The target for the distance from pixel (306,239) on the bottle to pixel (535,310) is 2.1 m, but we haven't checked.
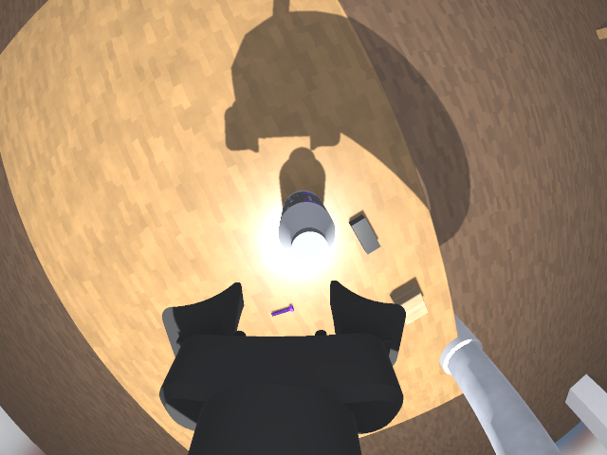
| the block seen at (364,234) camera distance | 0.374 m |
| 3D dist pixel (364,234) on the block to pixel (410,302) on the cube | 0.124 m |
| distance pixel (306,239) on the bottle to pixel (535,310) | 1.819 m |
